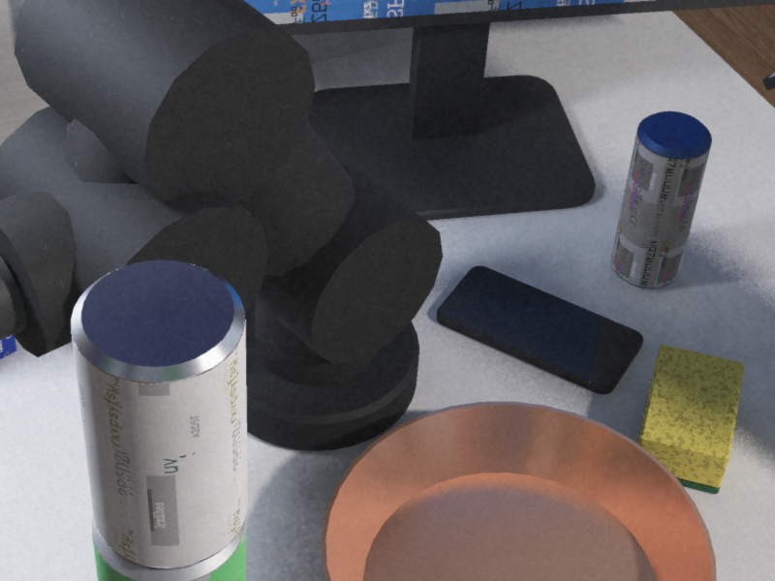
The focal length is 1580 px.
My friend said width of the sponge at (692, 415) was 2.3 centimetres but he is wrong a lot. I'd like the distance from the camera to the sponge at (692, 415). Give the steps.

True size ≈ 5.9 cm
Edge pixels: (645, 409), (733, 429)
Apparent size = √((733 - 645)² + (429 - 409)²) = 90 px
Depth = focal length · true size / apparent size = 1580 · 5.9 / 90 = 103.6 cm
